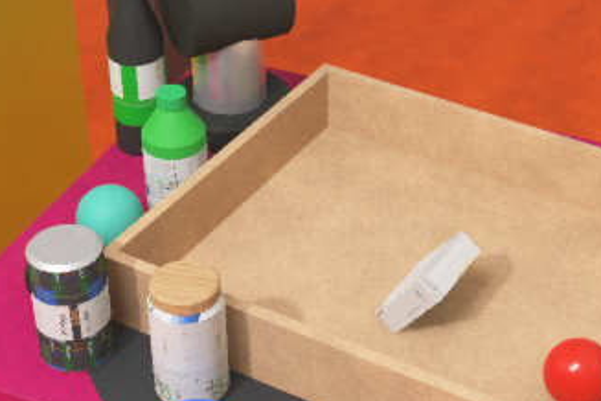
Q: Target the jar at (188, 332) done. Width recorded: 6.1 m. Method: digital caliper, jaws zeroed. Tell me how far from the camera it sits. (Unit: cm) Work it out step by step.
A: 6.1 m can't be right, so I'll go by the picture.
Physical size ≈ 6.1 cm
Opposite edges: (151, 334), (225, 328)
Size in the image = √((225 − 151)² + (334 − 328)²) = 74 px
Focal length ≈ 1400 px
Depth = focal length × physical size / size in the image = 1400 × 6.1 / 74 = 115.4 cm
